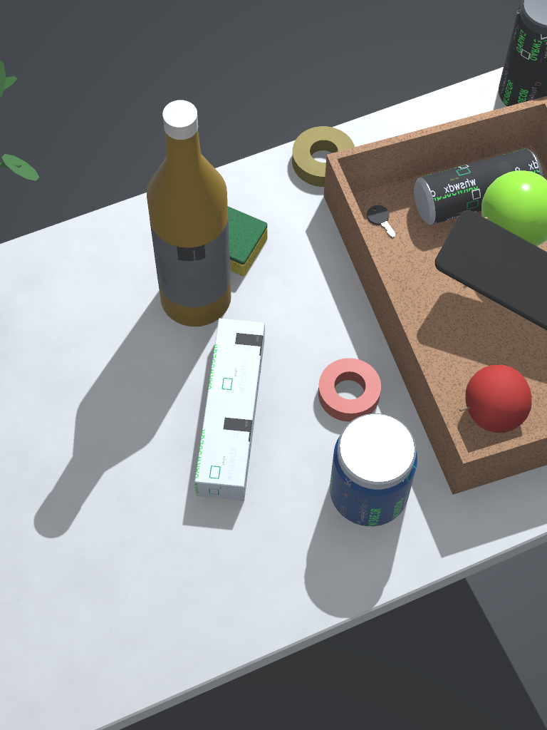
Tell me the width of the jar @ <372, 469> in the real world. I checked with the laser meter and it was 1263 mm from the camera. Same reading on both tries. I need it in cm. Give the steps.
Depth = 126.3 cm (as stated)
Edges: (332, 464), (414, 474)
Size in the image = sqrt((414 - 332)^2 + (474 - 464)^2) = 83 px
Focal length: about 1280 px
Actual size = depth * size in the image / focal length = 126.3 * 83 / 1280 = 8.2 cm
